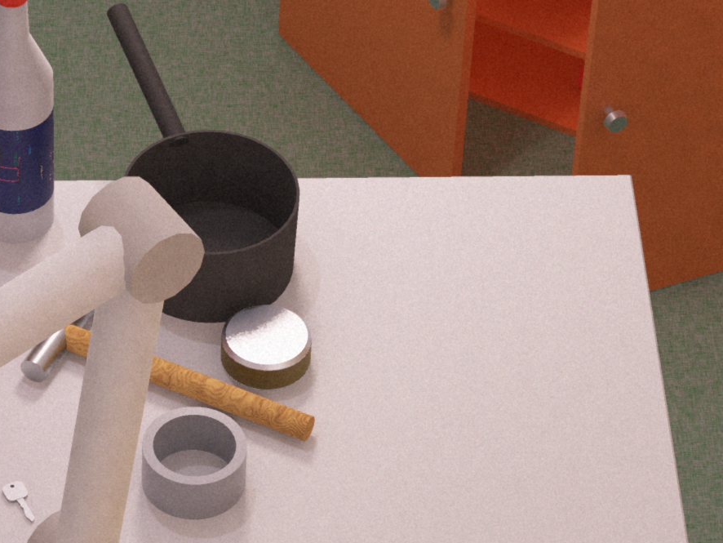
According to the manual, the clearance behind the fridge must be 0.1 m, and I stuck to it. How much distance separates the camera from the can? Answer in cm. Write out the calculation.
Actual size ≈ 8.4 cm
Edges: (221, 347), (311, 347)
Apparent size = 311 - 221 = 90 px
Focal length ≈ 4090 px
Distance = focal length * actual size / apparent size = 4090 * 8.4 / 90 = 381.7 cm
